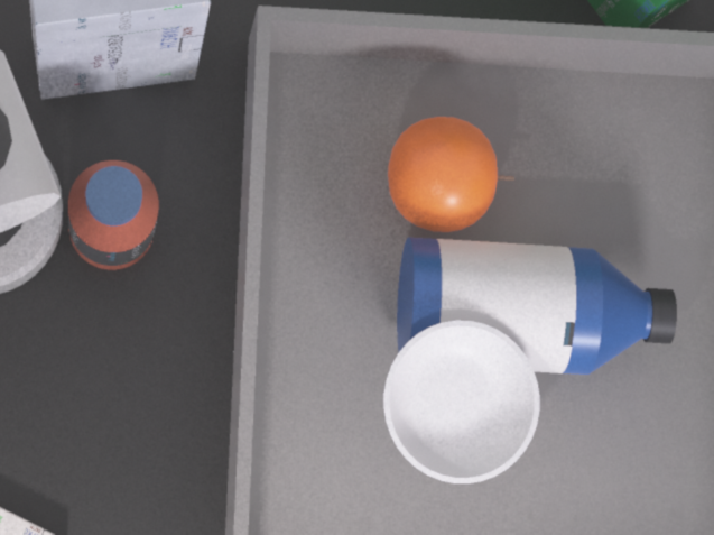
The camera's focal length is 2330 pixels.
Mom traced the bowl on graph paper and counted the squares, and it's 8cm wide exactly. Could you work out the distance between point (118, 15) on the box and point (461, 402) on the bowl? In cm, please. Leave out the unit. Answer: 27.6
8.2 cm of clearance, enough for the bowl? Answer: yes
